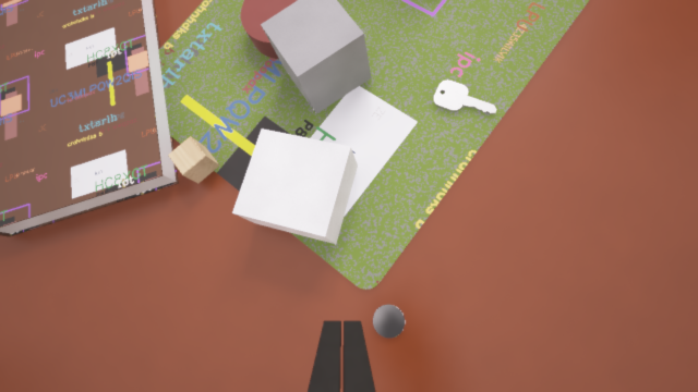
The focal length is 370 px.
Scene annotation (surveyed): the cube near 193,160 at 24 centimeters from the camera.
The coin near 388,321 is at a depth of 21.4 centimeters.
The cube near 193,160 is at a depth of 24 centimeters.
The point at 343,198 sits 22.2 centimeters from the camera.
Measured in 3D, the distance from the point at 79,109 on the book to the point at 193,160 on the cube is 10.7 centimeters.
